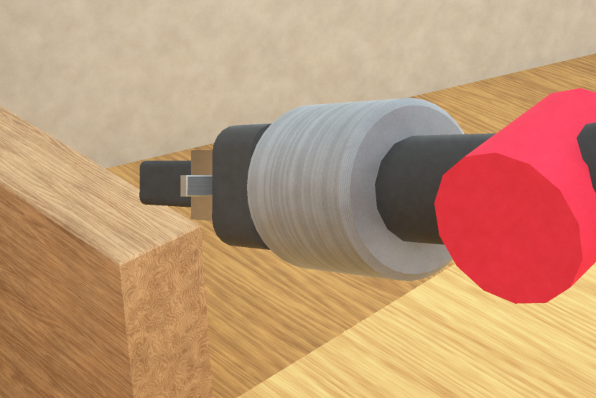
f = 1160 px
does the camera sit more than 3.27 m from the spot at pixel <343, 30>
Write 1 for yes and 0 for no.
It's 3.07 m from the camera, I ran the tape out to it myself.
0
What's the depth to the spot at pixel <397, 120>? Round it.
approximately 0.45 m
